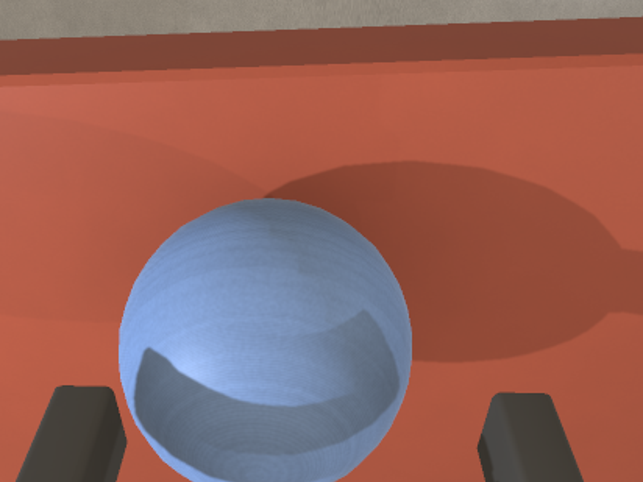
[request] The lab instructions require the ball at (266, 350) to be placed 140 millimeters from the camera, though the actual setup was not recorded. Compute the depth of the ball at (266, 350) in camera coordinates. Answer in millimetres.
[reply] roughly 104 millimeters
